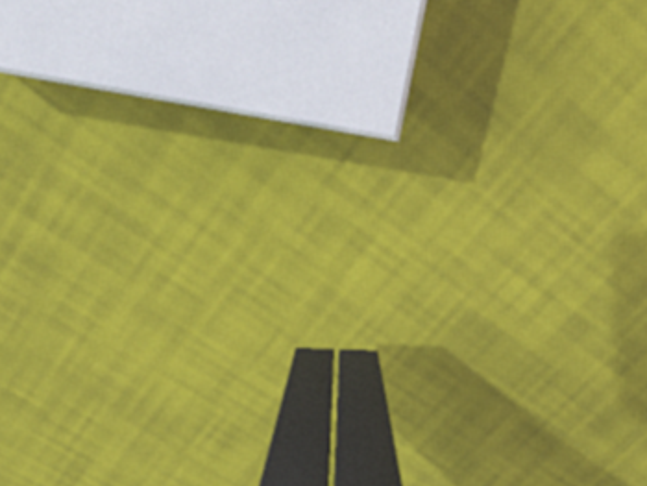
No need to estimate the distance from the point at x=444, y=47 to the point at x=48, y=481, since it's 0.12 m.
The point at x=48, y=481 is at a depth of 0.14 m.
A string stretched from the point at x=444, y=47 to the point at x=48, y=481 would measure 0.12 m.
